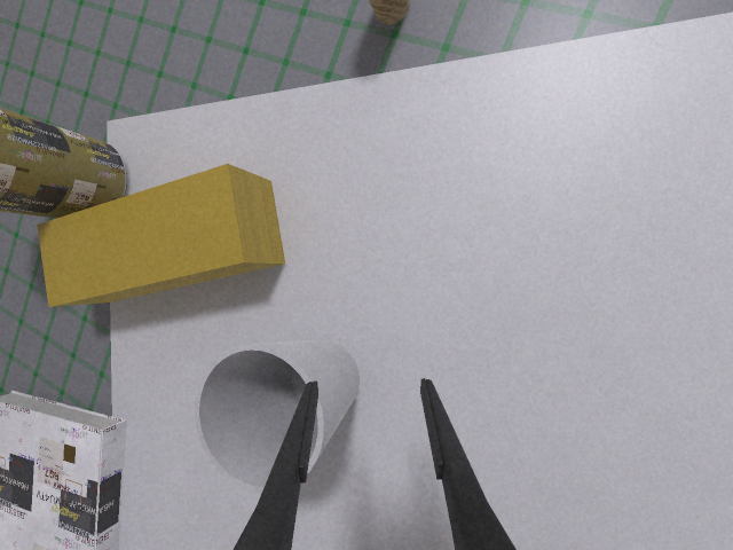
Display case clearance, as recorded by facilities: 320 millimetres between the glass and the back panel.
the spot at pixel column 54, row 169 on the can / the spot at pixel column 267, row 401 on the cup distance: 209 millimetres.
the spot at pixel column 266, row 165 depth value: 290 millimetres.
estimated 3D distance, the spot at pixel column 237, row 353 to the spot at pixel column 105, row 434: 191 millimetres.
